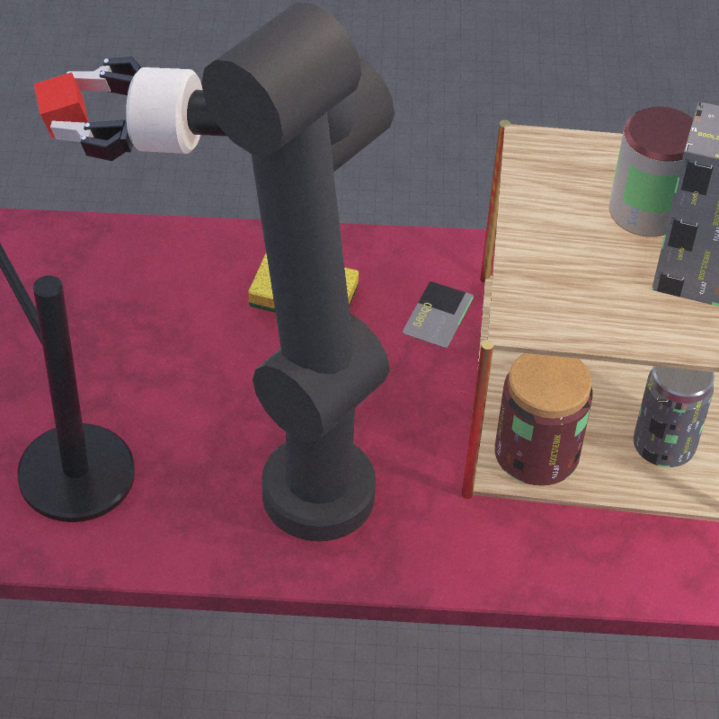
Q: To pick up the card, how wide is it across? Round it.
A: 5 centimeters.
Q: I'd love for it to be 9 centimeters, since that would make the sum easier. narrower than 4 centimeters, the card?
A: Nope.
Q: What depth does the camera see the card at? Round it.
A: 198 centimeters.
